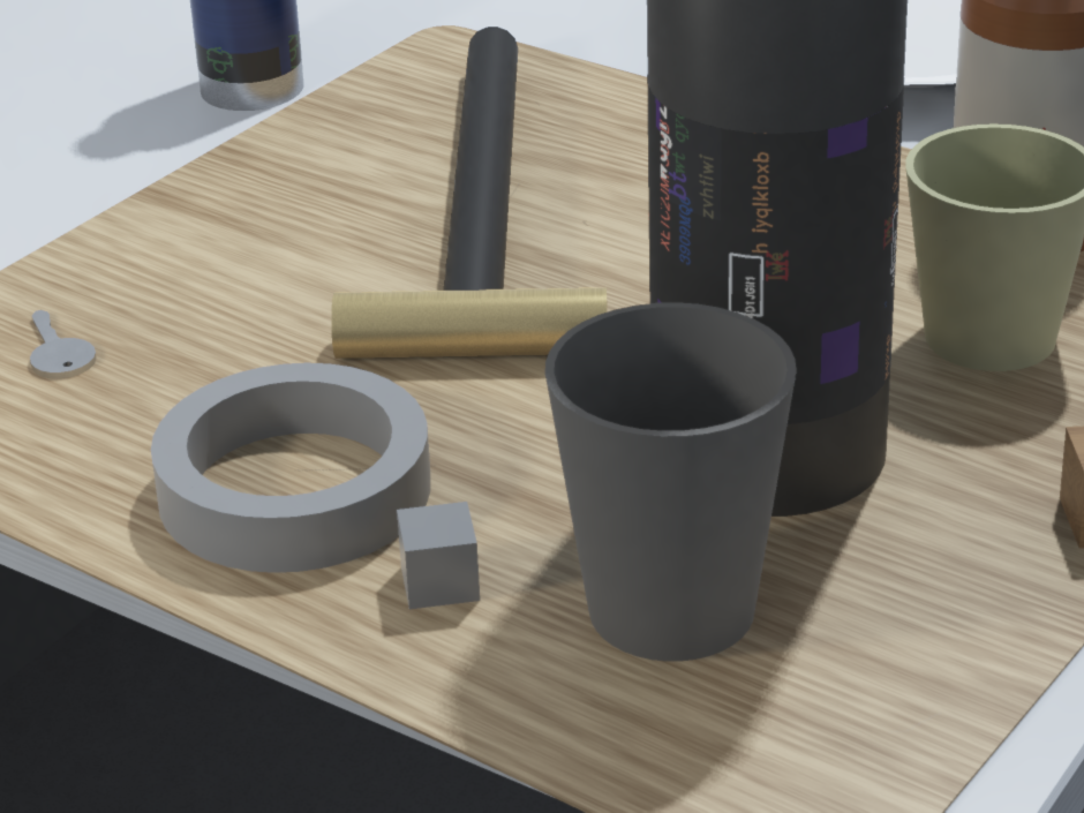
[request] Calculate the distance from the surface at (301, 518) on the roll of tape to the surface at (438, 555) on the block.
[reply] 2.1 inches
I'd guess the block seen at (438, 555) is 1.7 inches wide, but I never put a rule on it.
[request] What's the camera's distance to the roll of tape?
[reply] 33.8 inches
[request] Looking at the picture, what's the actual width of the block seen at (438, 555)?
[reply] 1 inch
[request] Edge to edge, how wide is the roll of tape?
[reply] 3.9 inches
